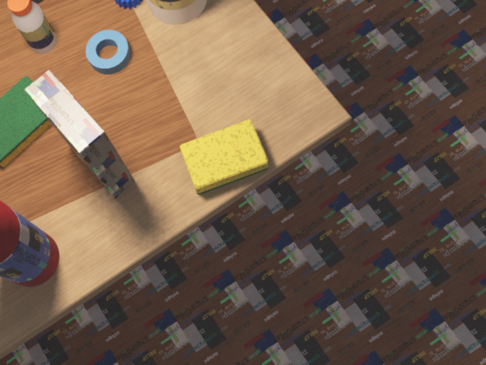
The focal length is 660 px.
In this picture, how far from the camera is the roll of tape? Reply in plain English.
The depth of the roll of tape is 0.956 m.
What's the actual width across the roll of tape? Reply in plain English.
The physical width of the roll of tape comes out to 0.06 m.
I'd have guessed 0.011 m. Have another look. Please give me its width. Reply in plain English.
The true width of the roll of tape is 0.06 m.
